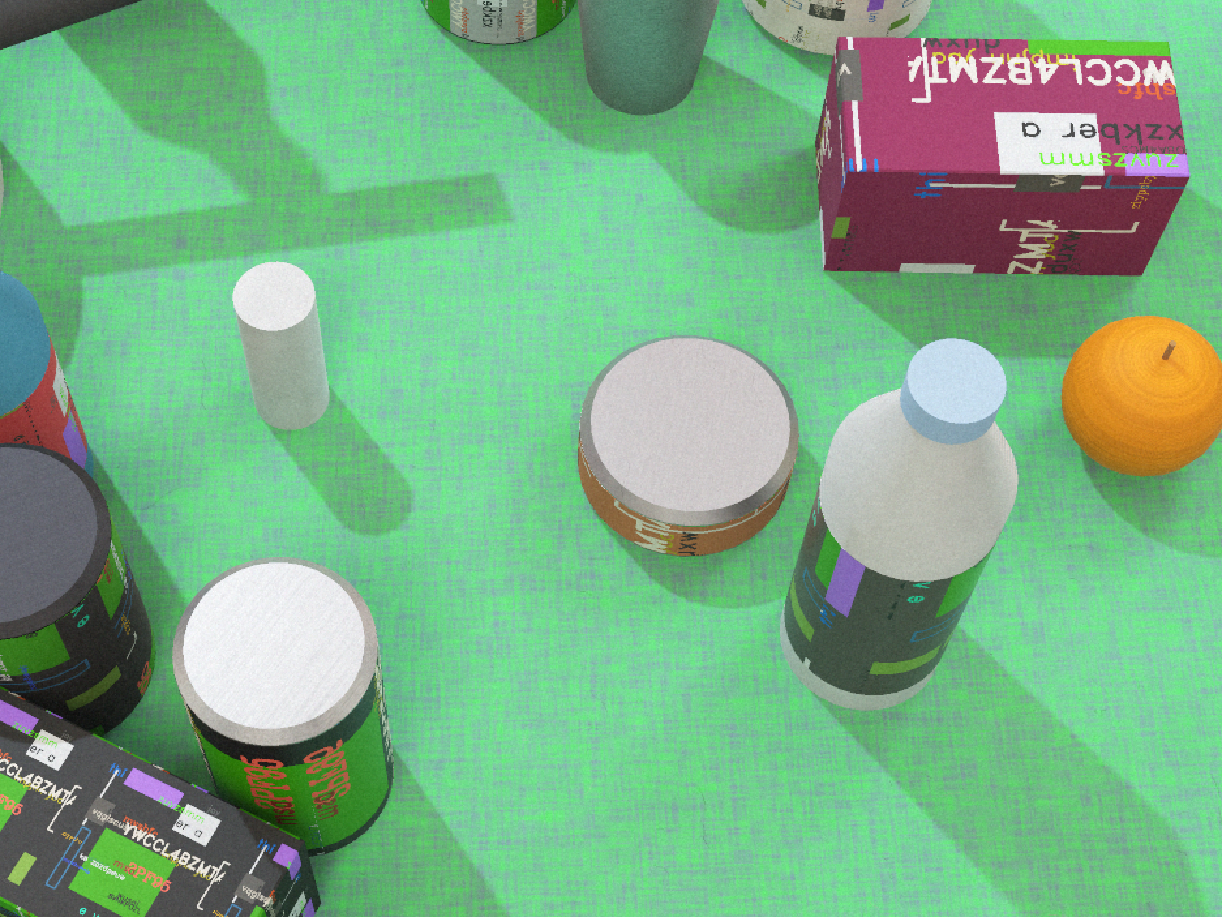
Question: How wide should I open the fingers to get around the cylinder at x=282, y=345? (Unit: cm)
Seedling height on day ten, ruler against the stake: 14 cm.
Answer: 3

